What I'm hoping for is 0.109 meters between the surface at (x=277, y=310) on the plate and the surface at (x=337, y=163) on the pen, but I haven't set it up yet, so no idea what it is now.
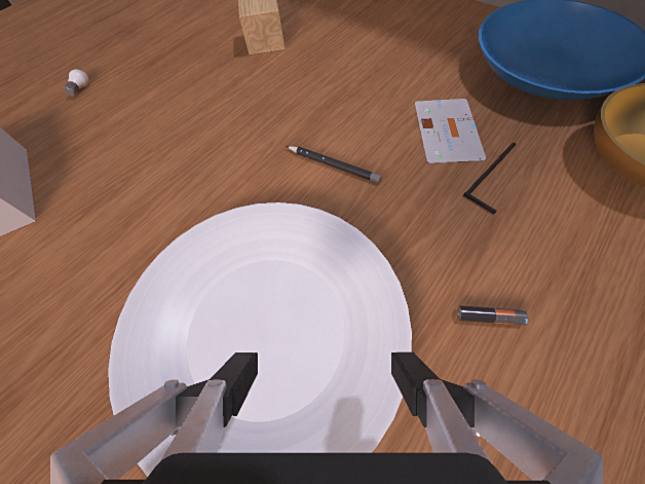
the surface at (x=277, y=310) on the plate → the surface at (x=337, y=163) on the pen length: 0.145 meters
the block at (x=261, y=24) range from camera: 0.376 meters
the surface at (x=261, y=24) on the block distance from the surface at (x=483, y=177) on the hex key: 0.302 meters
